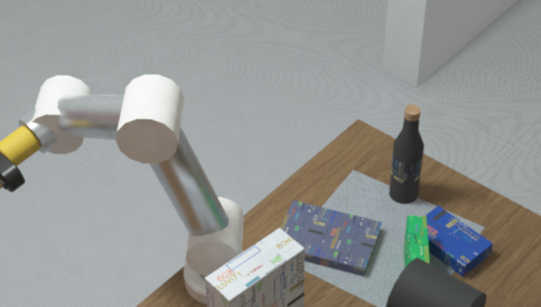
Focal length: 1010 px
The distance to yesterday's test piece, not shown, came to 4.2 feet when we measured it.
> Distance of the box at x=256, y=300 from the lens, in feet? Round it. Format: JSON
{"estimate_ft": 6}
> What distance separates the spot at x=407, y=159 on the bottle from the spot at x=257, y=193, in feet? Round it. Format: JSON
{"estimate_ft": 4}
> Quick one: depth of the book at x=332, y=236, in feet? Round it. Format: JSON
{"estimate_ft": 7}
